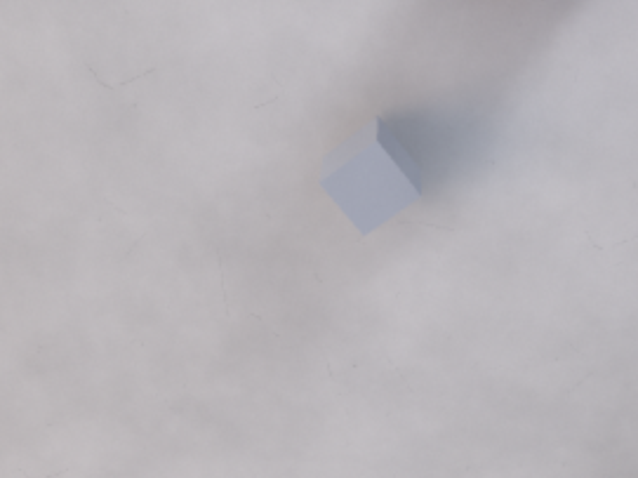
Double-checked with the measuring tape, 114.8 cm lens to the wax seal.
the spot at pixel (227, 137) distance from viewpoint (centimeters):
42.1
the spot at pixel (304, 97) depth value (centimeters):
41.1
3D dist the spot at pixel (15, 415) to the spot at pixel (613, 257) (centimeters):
30.6
